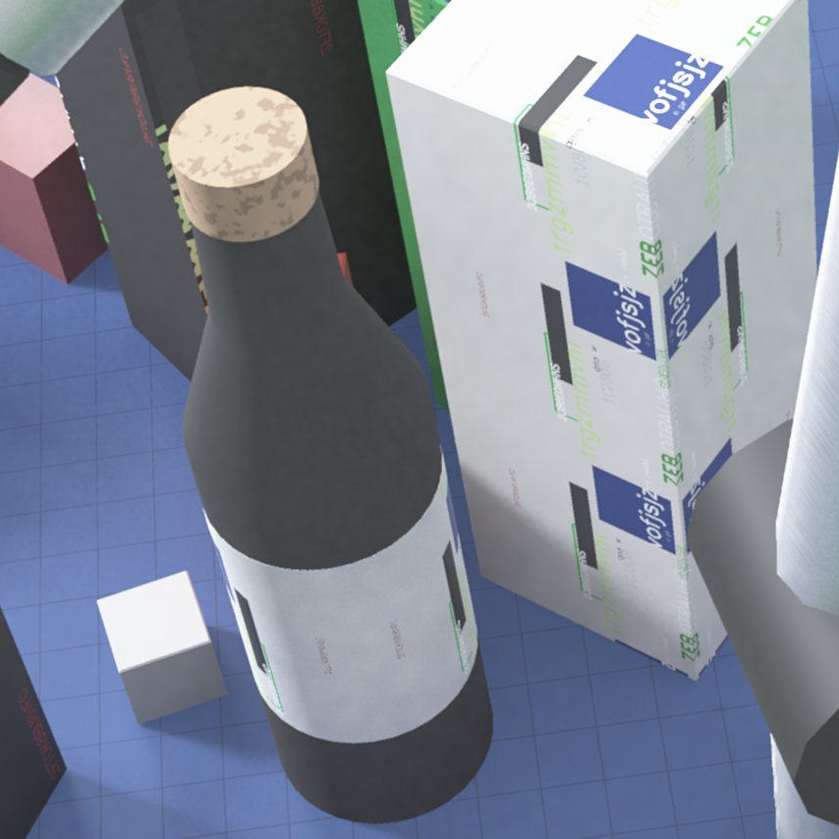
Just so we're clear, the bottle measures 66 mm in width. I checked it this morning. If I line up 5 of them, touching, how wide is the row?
330 mm.
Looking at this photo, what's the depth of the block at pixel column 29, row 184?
1000 mm.
